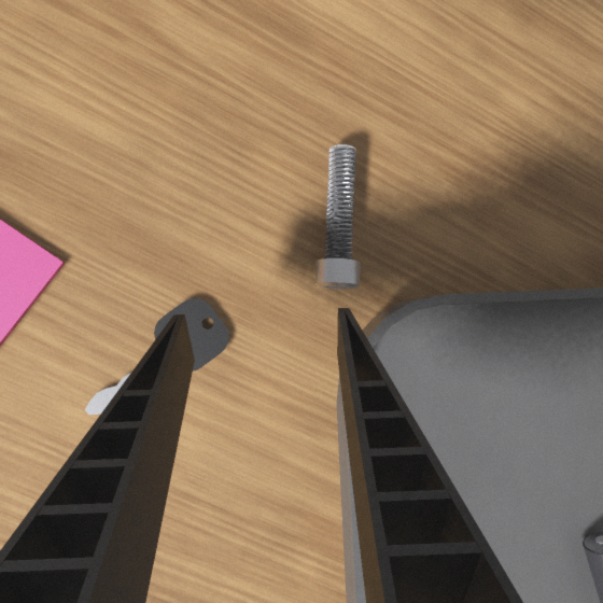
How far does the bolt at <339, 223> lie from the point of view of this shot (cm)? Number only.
16
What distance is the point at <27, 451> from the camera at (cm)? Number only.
16
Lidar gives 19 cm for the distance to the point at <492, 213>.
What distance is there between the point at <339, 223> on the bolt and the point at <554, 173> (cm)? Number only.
10
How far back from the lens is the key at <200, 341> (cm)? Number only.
17
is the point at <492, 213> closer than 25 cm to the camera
Yep.
